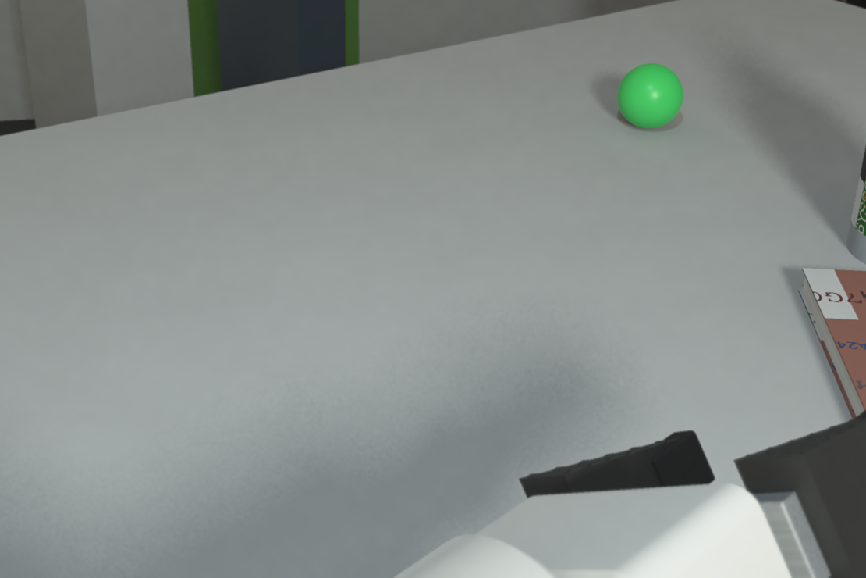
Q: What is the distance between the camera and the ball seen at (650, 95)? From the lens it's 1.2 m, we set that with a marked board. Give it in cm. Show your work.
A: Depth = 120.0 cm (your figure)
No estimate is needed, so the answer is 120.0 cm.
